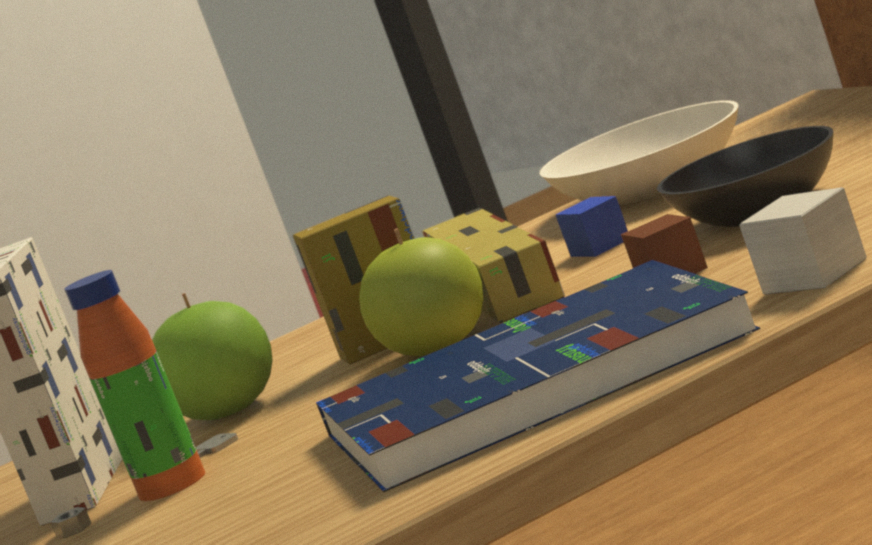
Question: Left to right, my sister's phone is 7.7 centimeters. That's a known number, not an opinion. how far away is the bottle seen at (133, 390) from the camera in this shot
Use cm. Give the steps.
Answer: Actual span ~ 4.2 cm
Edge pixels: (97, 398), (164, 371)
Apparent span = sqrt((164 - 97)**2 + (398 - 371)**2) = 72 px
Focal length ~ 2070 px
Distance from the camera = focal length * actual span / apparent span = 2070 * 4.2 / 72 = 120.8 cm
